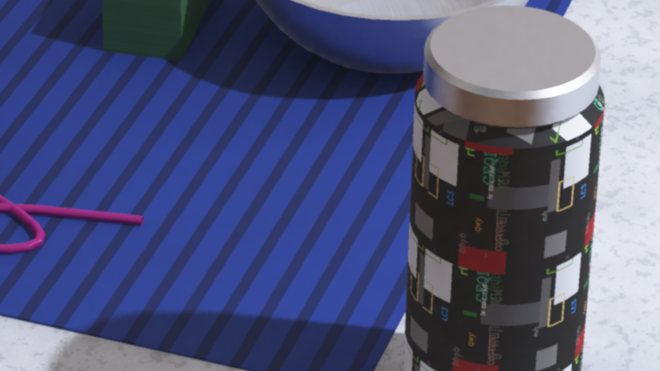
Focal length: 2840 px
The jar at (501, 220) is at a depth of 98 centimeters.
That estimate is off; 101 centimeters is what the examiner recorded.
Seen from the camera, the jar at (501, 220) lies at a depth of 101 centimeters.
